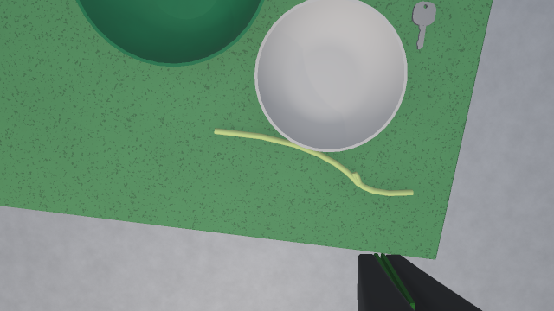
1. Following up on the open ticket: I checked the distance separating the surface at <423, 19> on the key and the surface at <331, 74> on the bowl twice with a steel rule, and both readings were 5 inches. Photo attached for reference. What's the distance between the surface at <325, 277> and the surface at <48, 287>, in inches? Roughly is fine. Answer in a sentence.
I get 45 inches.
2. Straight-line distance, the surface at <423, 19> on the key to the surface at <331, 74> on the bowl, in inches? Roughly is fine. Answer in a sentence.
No need to estimate: it's 5 inches.
